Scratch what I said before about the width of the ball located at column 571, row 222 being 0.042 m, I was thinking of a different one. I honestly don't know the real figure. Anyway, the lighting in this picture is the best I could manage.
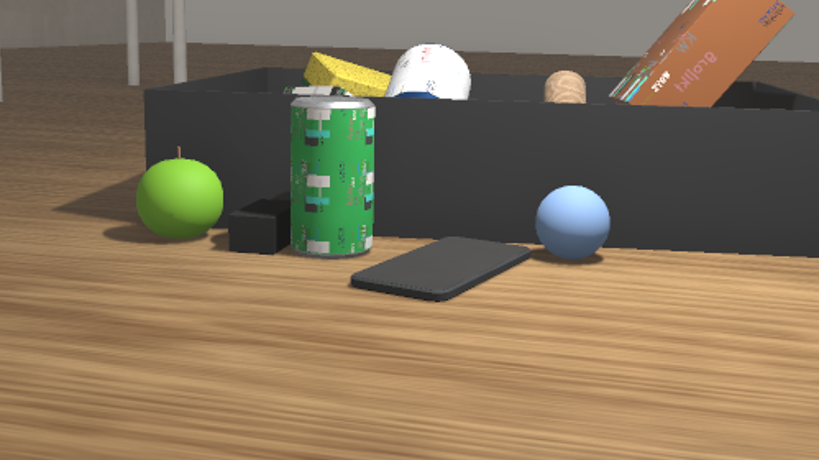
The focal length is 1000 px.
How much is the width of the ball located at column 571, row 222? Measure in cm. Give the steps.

Distance from the camera ≈ 77.8 cm
Edges: (539, 239), (604, 206)
Apparent span = sqrt((604 - 539)^2 + (239 - 206)^2) = 73 px
True span = distance from the camera * apparent span / focal length = 77.8 * 73 / 1000 = 5.7 cm
